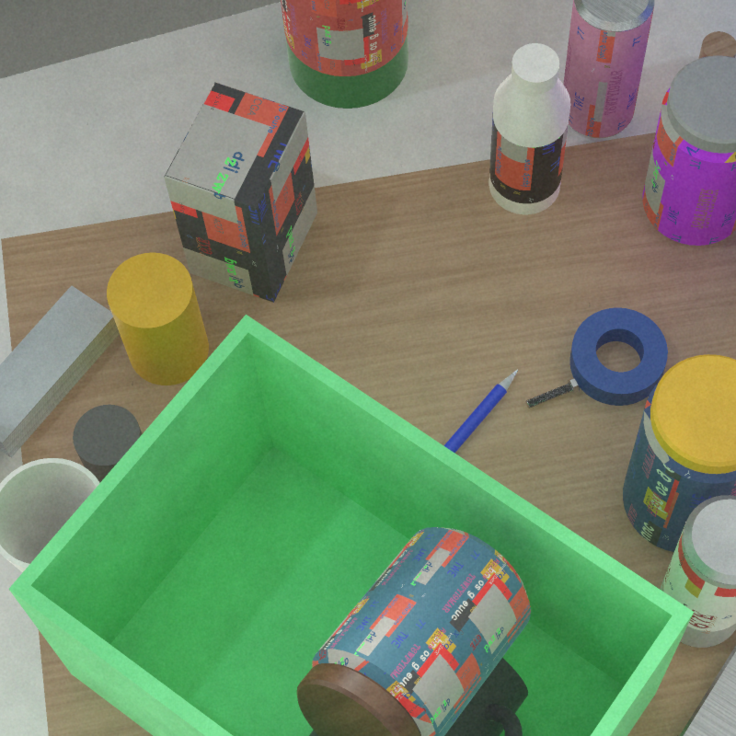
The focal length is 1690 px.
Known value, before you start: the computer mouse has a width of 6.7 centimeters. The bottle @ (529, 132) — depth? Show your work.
Real size ≈ 4.9 cm
Edges: (492, 126), (567, 131)
Size in pixels = √((567 − 492)² + (131 − 126)²) = 75 px
Depth = focal length × real size / size in pixels = 1690 × 4.9 / 75 = 110.4 cm
